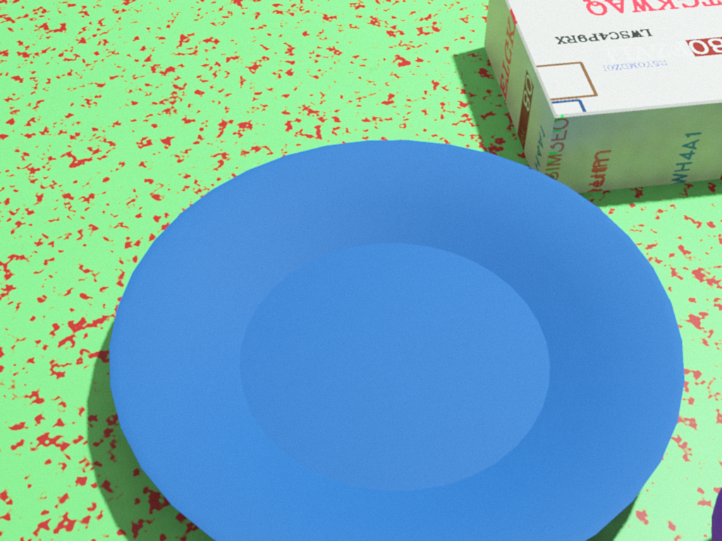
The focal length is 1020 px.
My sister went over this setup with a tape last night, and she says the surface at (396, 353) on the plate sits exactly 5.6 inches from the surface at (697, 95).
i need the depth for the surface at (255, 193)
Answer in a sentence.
In camera coordinates, the surface at (255, 193) has a depth of 14.1 inches.

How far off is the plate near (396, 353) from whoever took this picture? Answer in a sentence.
The distance between the lens and the plate near (396, 353) is 12.8 inches.

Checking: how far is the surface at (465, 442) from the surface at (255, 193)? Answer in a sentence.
The distance from the surface at (465, 442) to the surface at (255, 193) is 4.6 inches.

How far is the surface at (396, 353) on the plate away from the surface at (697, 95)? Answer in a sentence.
From the surface at (396, 353) on the plate to the surface at (697, 95) it is 5.6 inches.

